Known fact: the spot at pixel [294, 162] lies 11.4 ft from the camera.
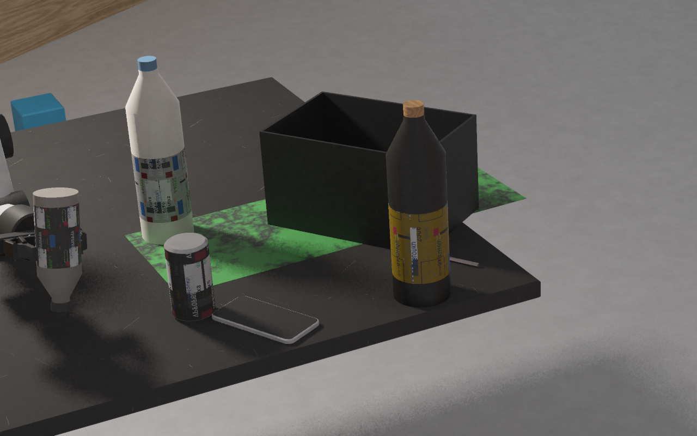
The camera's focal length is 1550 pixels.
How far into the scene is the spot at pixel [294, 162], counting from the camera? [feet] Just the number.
11.4
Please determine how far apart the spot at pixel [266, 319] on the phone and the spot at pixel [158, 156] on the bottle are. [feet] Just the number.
1.7
